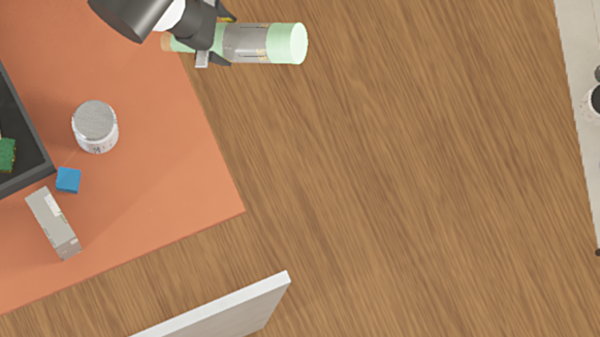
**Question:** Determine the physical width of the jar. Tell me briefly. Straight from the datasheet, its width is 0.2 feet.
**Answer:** 0.2 feet

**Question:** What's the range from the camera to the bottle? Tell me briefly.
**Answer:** Depth: 6.9 feet.

